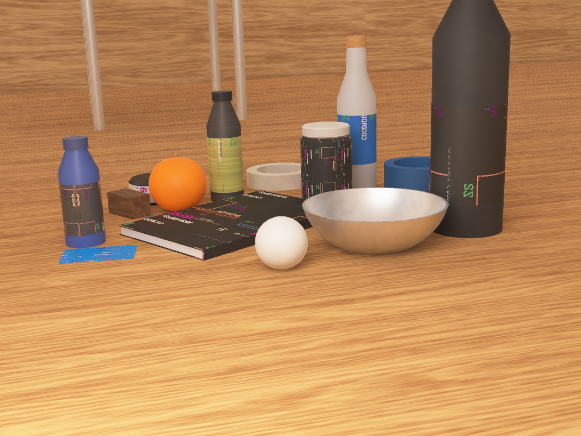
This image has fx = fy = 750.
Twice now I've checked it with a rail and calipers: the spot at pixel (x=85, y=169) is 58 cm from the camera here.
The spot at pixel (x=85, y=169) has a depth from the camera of 58 cm.
